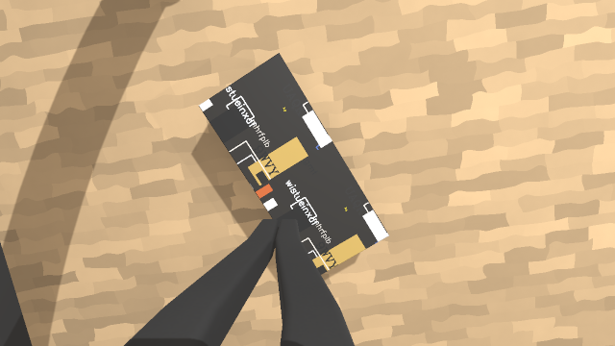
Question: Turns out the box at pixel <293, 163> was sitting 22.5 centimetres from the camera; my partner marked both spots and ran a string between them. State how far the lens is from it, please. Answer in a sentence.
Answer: I'll go with the given 22.5 centimetres.

